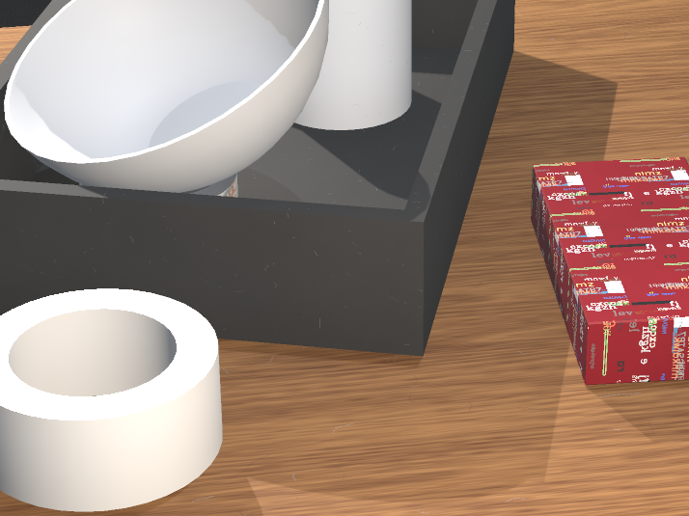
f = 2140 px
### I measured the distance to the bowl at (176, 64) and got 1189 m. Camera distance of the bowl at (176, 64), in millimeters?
That 1189 m doesn't fit this picture. I'd estimate 1189 mm.

